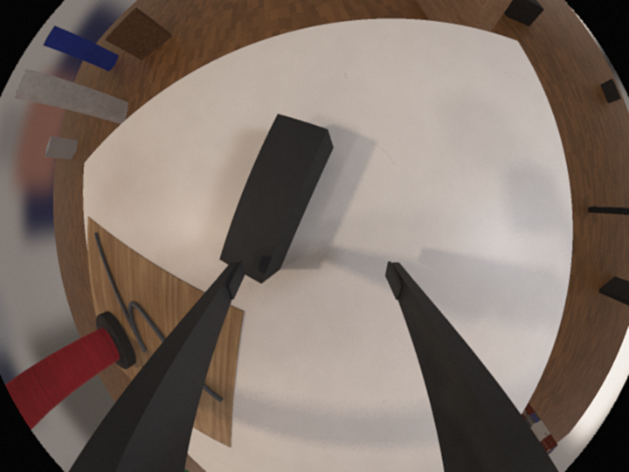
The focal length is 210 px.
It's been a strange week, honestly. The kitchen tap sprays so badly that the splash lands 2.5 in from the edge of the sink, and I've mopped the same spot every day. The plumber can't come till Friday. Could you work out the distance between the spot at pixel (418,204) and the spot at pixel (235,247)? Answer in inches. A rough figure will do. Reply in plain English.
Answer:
A string stretched from the spot at pixel (418,204) to the spot at pixel (235,247) would measure 4 in.
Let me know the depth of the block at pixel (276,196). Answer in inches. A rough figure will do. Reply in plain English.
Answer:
The scene depth at the block at pixel (276,196) is 4 in.
